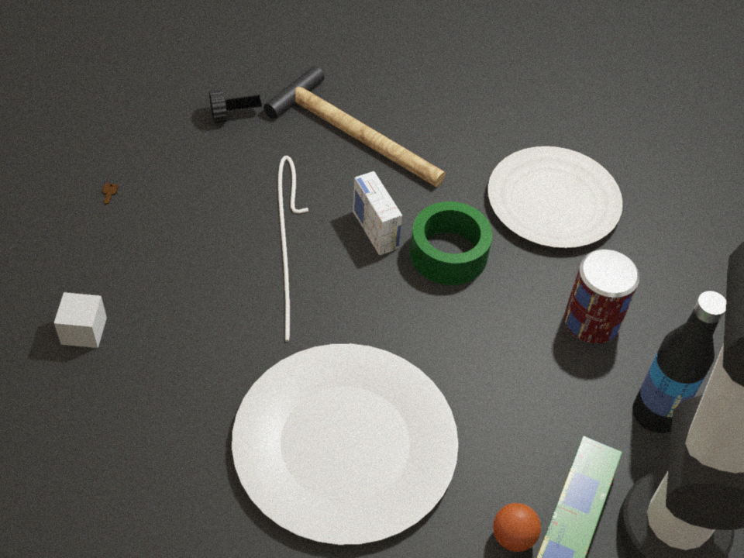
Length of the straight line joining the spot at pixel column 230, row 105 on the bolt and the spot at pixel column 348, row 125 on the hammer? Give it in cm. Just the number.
17.6
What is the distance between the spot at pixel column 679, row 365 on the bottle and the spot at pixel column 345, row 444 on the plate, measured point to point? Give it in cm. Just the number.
39.6
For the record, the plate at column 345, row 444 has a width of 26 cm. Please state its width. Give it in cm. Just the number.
26
